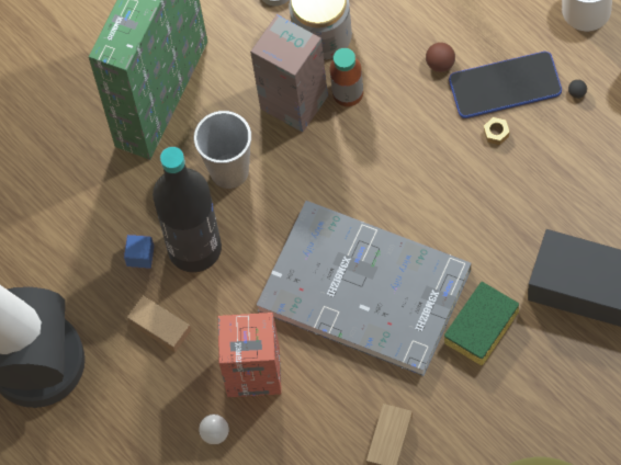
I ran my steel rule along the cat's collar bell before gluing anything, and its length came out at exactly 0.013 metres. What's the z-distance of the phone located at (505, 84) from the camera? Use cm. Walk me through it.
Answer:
Real size ≈ 15.0 cm
Opposite edges: (454, 97), (556, 72)
Size in pixels = √((556 - 454)² + (97 - 72)²) = 105 px
Focal length ≈ 2690 px
Distance = focal length · real size / size in pixels = 2690 · 15.0 / 105 = 384.3 cm
